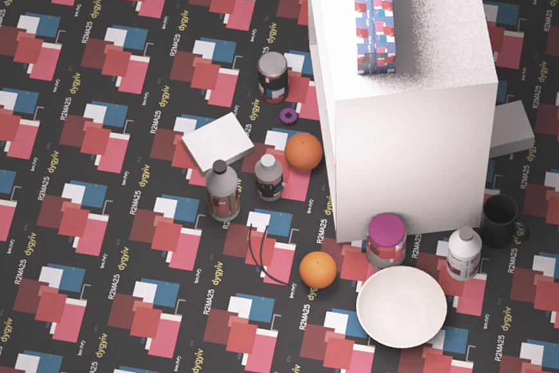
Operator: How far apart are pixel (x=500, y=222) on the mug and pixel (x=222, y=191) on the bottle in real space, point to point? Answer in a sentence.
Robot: From pixel (x=500, y=222) on the mug to pixel (x=222, y=191) on the bottle it is 61 cm.
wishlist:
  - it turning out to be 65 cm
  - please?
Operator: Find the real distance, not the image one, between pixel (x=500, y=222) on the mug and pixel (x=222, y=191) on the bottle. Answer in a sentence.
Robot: In the real scene, pixel (x=500, y=222) on the mug and pixel (x=222, y=191) on the bottle are separated by 61 cm, point to point.
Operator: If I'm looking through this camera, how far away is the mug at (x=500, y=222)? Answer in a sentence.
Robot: The camera sees the mug at (x=500, y=222) at a depth of 431 cm.
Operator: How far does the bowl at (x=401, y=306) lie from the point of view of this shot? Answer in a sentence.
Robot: The bowl at (x=401, y=306) sits 422 cm from the camera.
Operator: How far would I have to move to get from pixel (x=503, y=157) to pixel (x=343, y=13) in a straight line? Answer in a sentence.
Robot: Taking depth into account, pixel (x=503, y=157) and pixel (x=343, y=13) are 69 cm apart.
